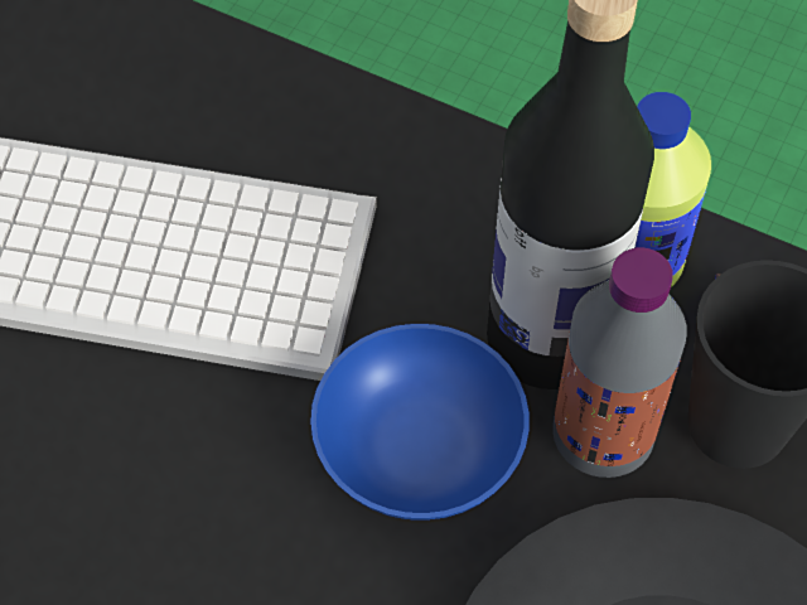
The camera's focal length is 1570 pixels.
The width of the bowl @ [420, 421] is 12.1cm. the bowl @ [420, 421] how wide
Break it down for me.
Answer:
True span = 12.1 cm, as given
There's nothing to calculate: the width is 12.1 cm.
